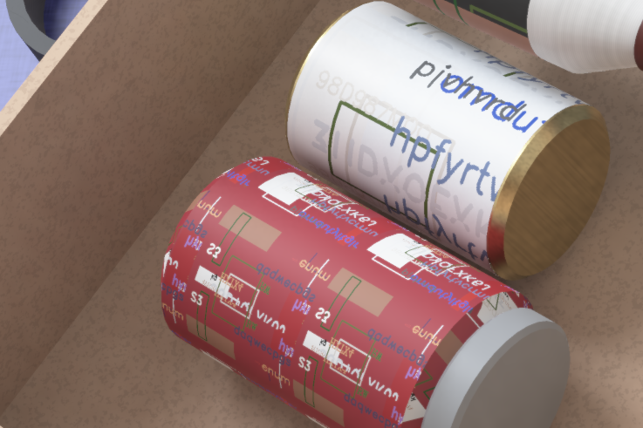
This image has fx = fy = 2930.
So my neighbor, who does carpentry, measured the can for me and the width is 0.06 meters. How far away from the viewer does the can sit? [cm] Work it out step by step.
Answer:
Physical size = 6.0 cm (from the question)
Endpoints: (400, 221), (492, 55)
Size in the image = √((492 - 400)² + (221 - 55)²) = 190 px
Distance from the camera = focal length · physical size / size in the image = 2930 · 6.0 / 190 = 92.5 cm
